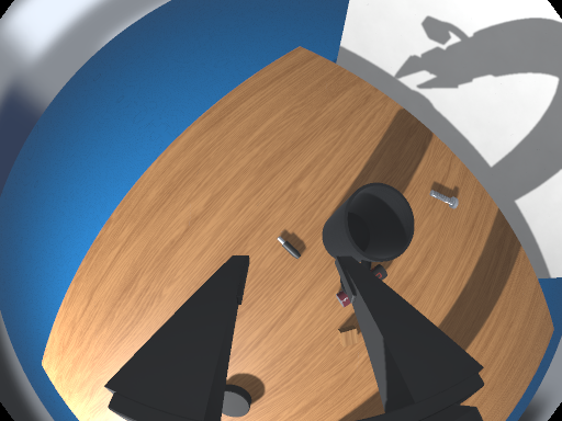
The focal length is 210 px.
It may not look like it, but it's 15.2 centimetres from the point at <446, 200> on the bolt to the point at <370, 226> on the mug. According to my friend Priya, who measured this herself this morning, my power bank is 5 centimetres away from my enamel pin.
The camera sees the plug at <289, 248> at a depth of 26.2 centimetres.
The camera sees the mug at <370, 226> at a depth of 26.3 centimetres.
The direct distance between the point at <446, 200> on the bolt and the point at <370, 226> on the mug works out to 15.2 centimetres.
